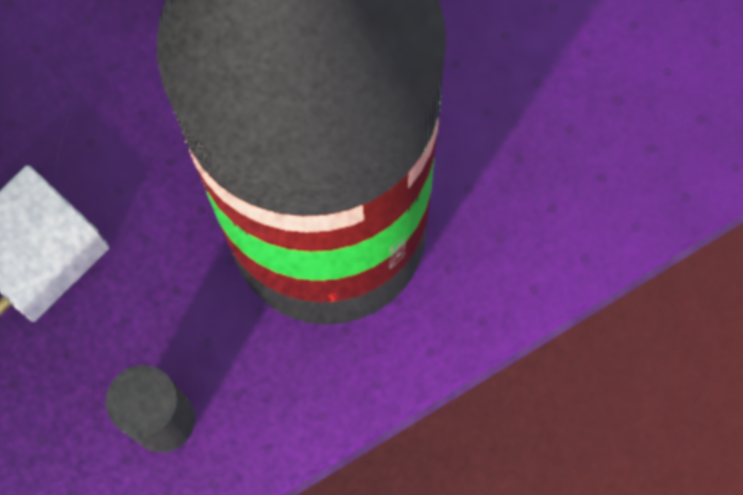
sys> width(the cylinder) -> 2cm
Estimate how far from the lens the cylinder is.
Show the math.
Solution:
True span: about 2.0 cm (given)
Edge pixels: (127, 433), (175, 385)
Apparent span = sqrt((175 - 127)^2 + (433 - 385)^2) = 68 px
Focal length: about 1420 px
Distance from the camera = focal length * true span / apparent span = 1420 * 2.0 / 68 = 41.8 cm
